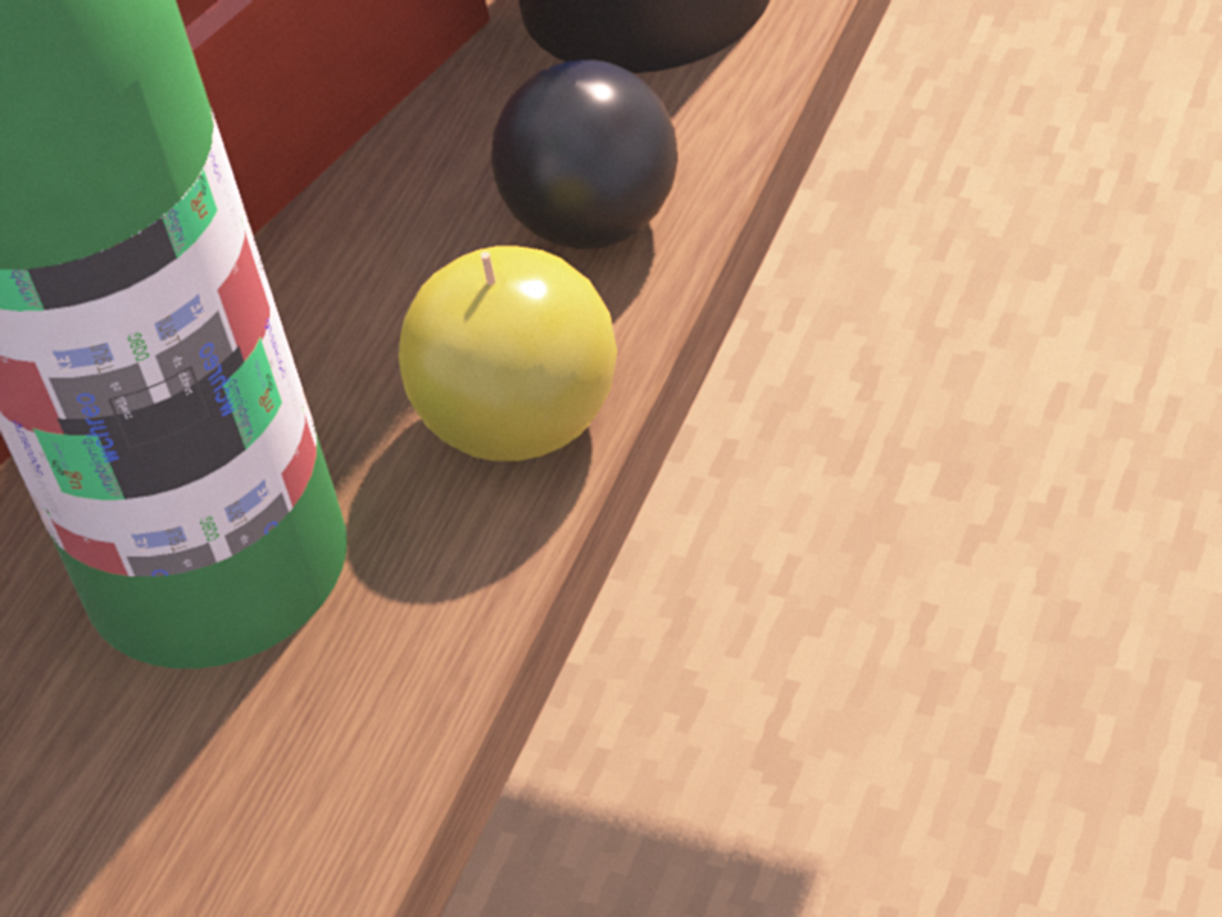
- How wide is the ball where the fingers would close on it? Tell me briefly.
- It's about 5.5 cm across.
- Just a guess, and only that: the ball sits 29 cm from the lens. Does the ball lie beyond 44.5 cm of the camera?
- Yes.
